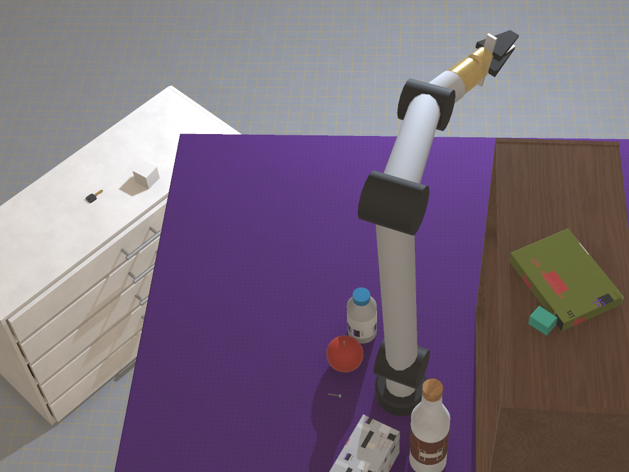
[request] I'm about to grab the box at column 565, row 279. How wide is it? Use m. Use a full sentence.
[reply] The true width of the box at column 565, row 279 is 0.13 metres.
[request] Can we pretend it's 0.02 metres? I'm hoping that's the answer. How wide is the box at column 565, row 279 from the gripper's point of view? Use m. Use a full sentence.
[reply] Width-wise, the box at column 565, row 279 comes in at 0.13 metres.
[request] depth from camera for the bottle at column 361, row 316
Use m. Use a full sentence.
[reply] The distance between the lens and the bottle at column 361, row 316 is 1.88 metres.
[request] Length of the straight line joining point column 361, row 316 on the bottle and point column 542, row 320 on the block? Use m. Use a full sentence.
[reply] A string stretched from point column 361, row 316 on the bottle to point column 542, row 320 on the block would measure 0.53 metres.
